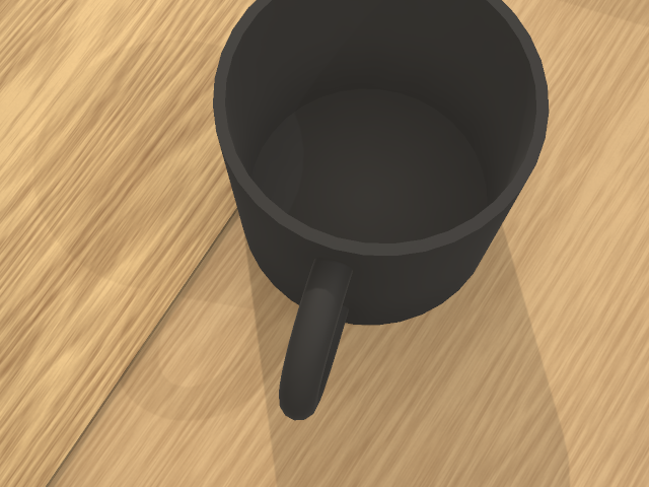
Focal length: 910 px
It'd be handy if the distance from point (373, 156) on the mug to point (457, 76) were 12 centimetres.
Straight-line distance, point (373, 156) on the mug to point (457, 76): 4 centimetres.
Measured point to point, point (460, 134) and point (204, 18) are 10 centimetres apart.
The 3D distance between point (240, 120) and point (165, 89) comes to 6 centimetres.
